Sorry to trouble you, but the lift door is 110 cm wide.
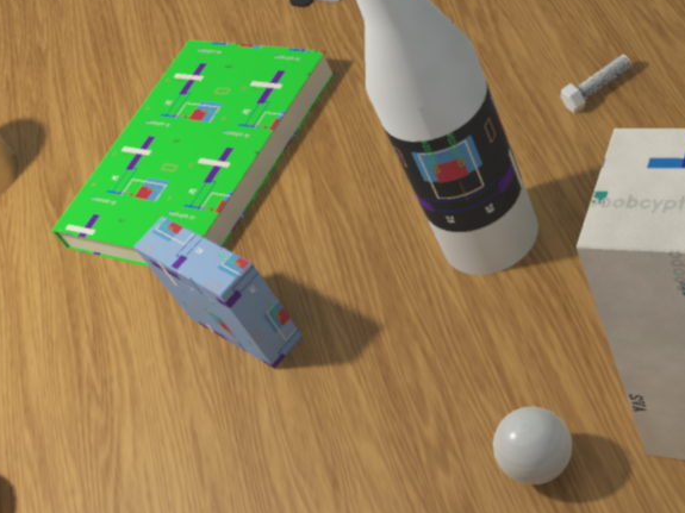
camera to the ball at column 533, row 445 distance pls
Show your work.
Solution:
Actual size ~ 3.8 cm
Edges: (493, 445), (571, 445)
Size in the image = 571 - 493 = 78 px
Focal length ~ 1170 px
Distance = focal length * actual size / size in the image = 1170 * 3.8 / 78 = 57.0 cm
